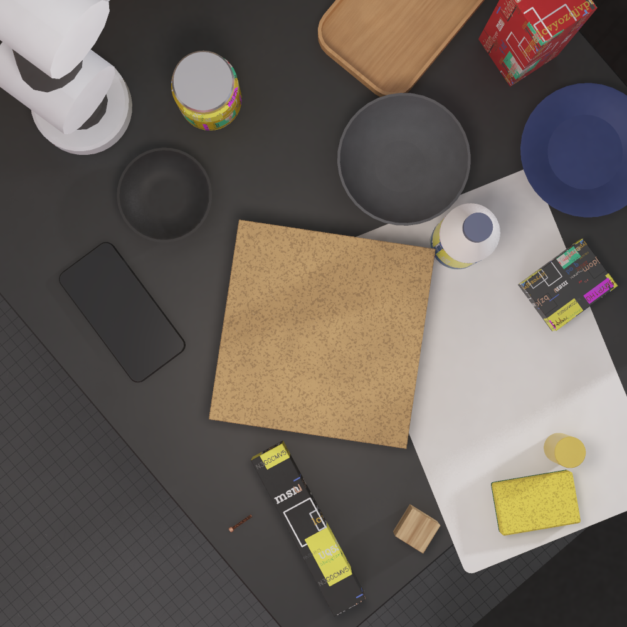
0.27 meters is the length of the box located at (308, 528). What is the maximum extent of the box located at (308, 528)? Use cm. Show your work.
True size ≈ 27.0 cm (from the question)
No estimate is needed, so the answer is 27.0 cm.
